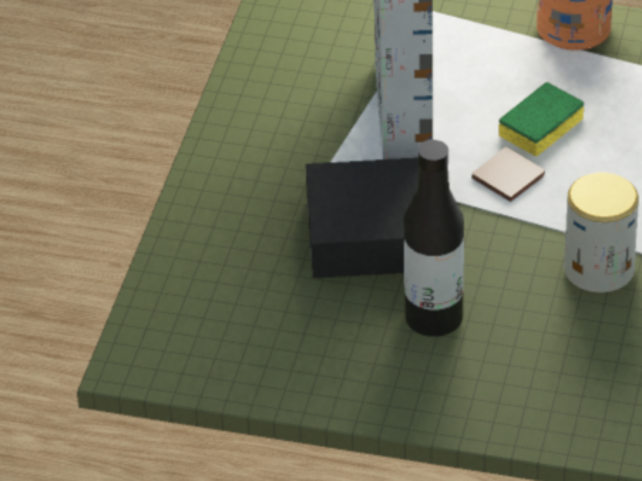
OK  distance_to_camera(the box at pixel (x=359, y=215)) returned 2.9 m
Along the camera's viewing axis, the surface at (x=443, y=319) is 2.8 m out.
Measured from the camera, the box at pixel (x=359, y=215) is 2.9 m away.
